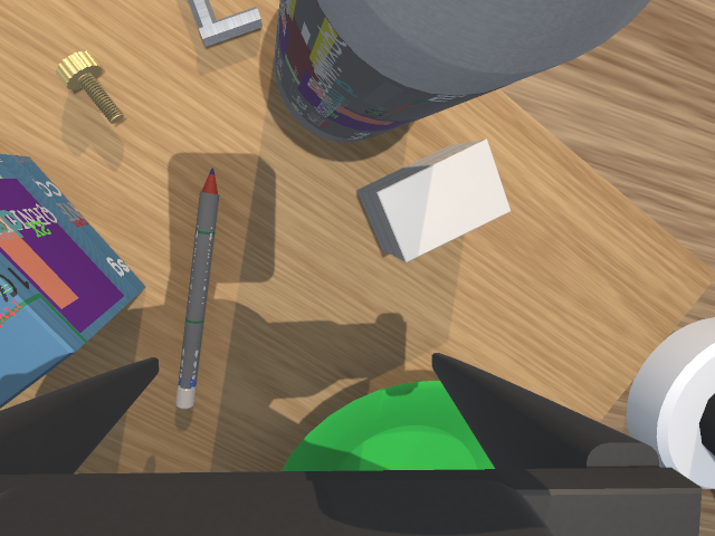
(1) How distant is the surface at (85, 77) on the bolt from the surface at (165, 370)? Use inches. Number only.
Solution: 4.8
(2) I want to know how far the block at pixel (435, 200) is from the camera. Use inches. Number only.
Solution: 5.9
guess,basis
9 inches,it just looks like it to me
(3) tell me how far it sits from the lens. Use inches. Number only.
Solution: 5.9
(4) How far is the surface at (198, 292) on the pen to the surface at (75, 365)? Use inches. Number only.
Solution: 2.6
